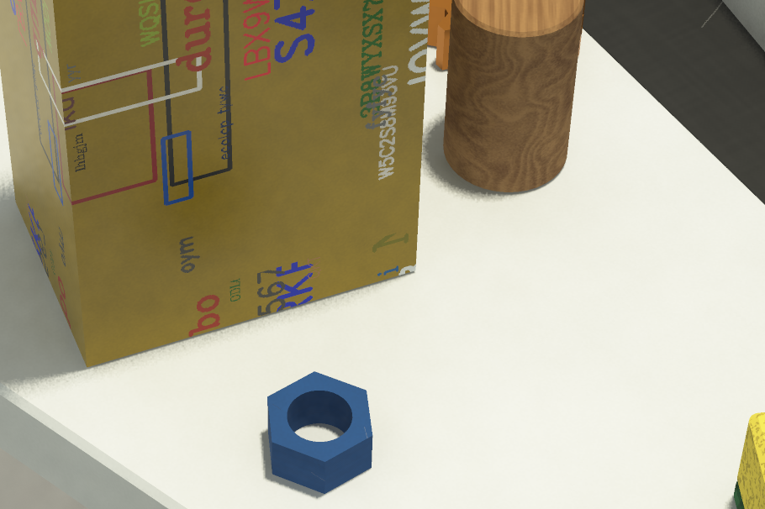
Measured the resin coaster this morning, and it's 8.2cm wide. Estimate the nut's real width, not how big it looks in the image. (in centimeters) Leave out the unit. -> 2.6
